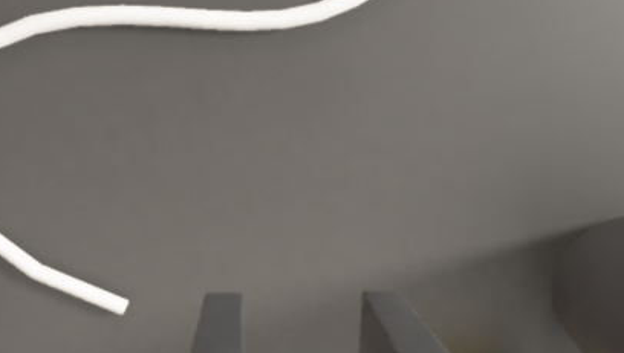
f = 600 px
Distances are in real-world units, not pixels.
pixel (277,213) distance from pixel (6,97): 11 cm
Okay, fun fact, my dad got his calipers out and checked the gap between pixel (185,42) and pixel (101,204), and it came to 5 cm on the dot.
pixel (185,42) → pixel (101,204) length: 5 cm
